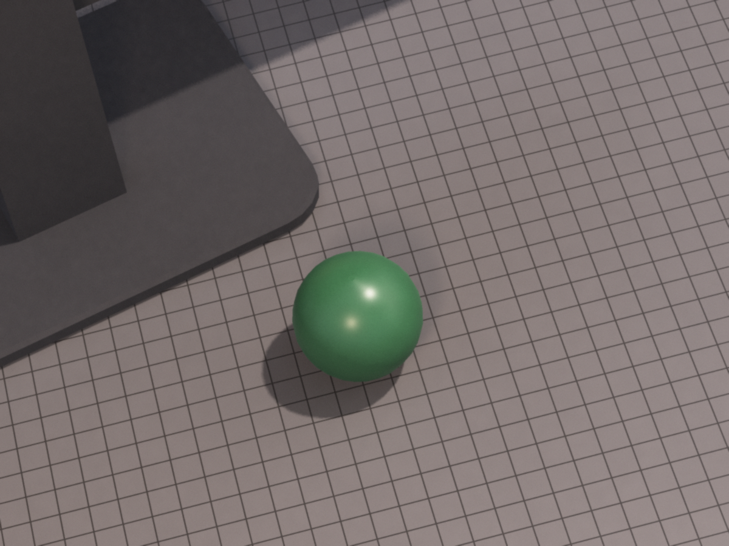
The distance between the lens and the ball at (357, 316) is 99.3 centimeters.
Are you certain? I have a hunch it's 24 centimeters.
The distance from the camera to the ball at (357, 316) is 99.3 centimeters.
